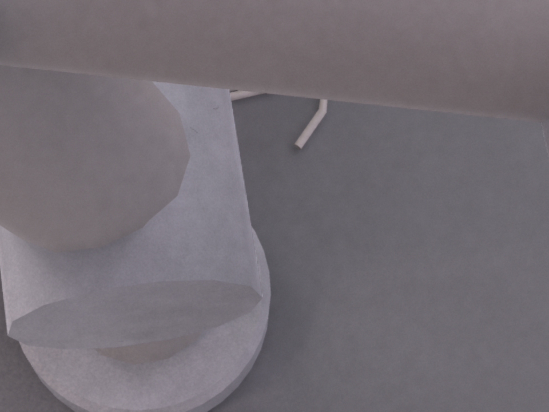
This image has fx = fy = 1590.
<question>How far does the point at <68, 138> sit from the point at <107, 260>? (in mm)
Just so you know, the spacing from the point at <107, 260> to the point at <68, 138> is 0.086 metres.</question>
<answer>86mm</answer>
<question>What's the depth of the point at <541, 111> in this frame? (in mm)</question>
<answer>392mm</answer>
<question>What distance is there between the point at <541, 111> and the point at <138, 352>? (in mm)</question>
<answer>343mm</answer>
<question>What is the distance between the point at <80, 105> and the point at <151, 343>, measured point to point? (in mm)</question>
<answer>256mm</answer>
